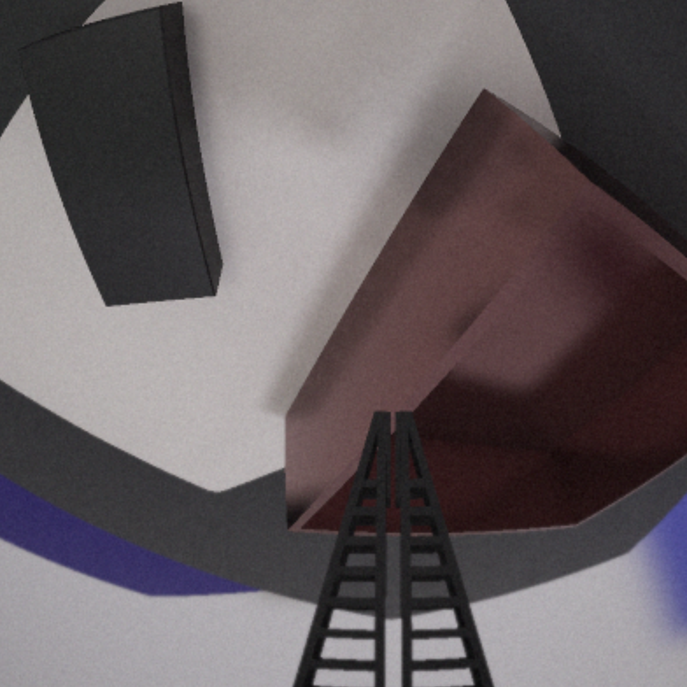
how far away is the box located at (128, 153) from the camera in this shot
12.9cm.

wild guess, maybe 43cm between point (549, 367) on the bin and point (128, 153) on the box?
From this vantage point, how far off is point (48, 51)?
9.7cm.

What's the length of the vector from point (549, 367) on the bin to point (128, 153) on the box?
27.1cm.

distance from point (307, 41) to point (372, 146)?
5cm.

